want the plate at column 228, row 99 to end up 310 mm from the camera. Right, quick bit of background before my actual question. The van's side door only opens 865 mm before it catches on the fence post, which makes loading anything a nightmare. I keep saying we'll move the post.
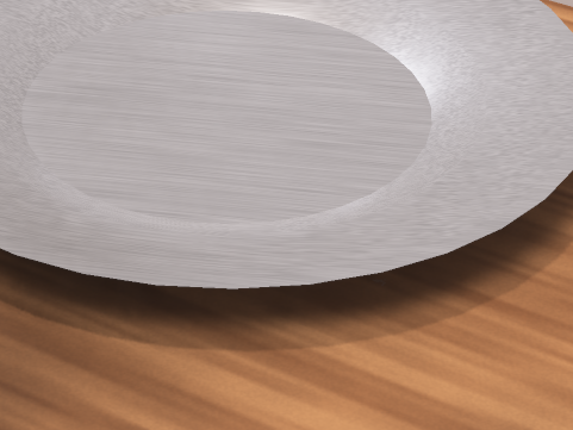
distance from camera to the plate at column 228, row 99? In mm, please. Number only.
414
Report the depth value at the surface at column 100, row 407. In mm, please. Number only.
329
